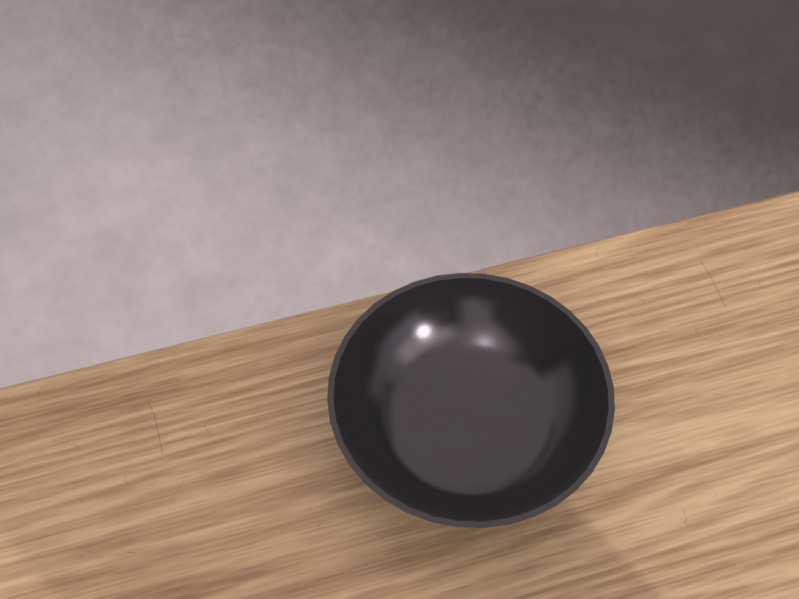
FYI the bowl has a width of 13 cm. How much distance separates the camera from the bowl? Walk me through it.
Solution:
True span ≈ 13.0 cm (as stated)
Endpoints: (327, 400), (614, 400)
Apparent span = 614 - 327 = 287 px
Focal length ≈ 1390 px
Depth = focal length · true span / apparent span = 1390 · 13.0 / 287 = 63.0 cm
